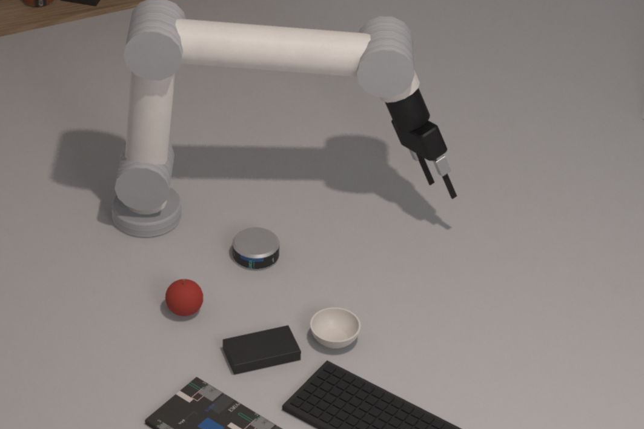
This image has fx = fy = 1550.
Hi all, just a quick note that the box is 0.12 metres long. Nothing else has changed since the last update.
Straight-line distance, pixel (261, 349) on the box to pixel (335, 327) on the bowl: 0.15 metres.
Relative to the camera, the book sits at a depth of 2.43 metres.
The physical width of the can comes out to 0.08 metres.
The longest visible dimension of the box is 0.12 metres.
